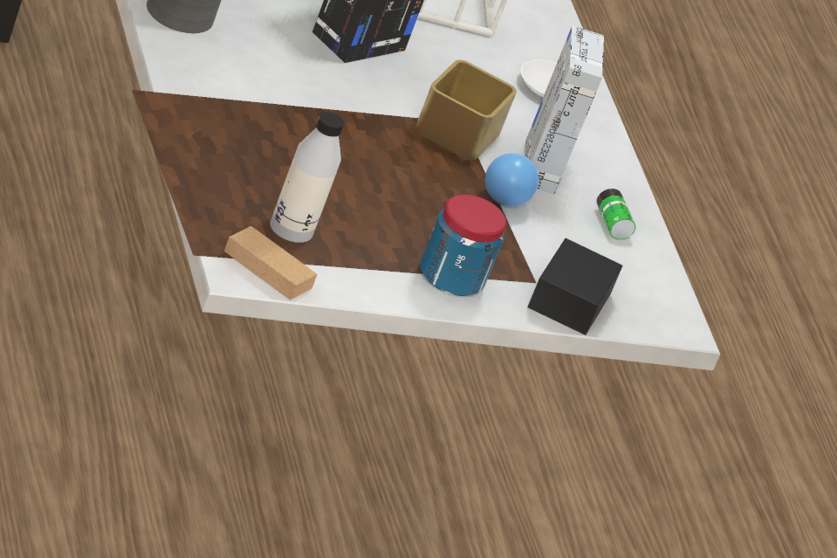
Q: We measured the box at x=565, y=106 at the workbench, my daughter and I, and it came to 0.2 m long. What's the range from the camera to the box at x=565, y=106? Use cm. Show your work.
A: Actual size = 20.0 cm (from the question)
Opposite edges: (537, 173), (594, 32)
Size in pixels = √((594 − 537)² + (173 − 32)²) = 152 px
Focal length ≈ 4160 px
Distance = focal length × actual size ÷ size in pixels = 4160 × 20.0 ÷ 152 = 547.4 cm
